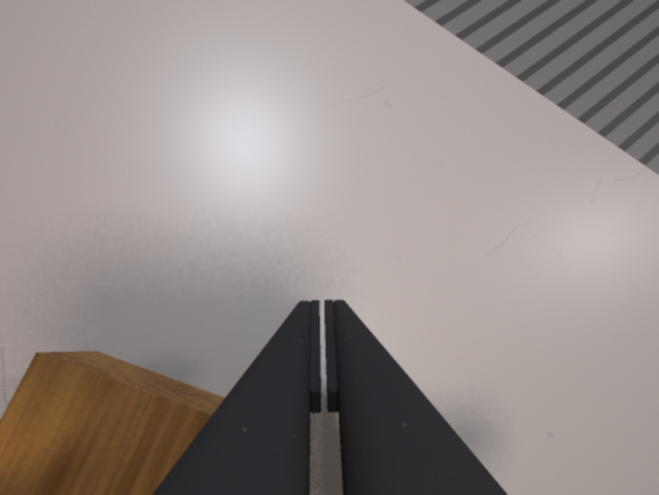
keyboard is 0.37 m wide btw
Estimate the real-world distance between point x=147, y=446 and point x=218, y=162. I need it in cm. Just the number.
7.9
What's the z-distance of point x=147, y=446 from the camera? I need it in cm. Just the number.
8.2
